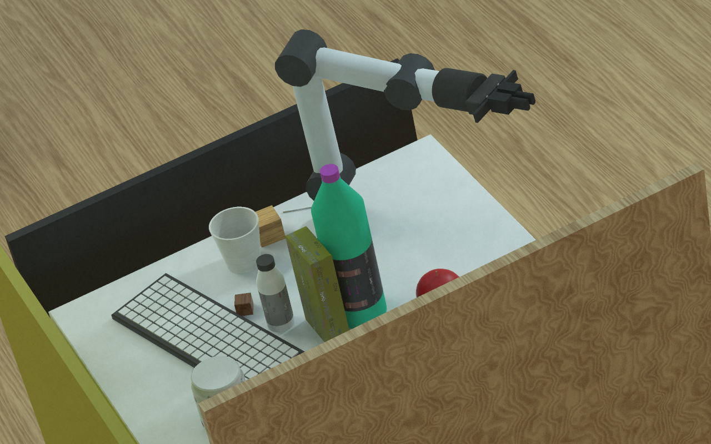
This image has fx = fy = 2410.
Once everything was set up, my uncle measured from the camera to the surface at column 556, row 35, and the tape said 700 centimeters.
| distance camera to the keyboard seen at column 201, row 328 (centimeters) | 507 |
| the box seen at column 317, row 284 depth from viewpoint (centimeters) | 487 |
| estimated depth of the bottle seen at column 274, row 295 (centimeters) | 498 |
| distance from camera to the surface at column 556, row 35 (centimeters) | 700 |
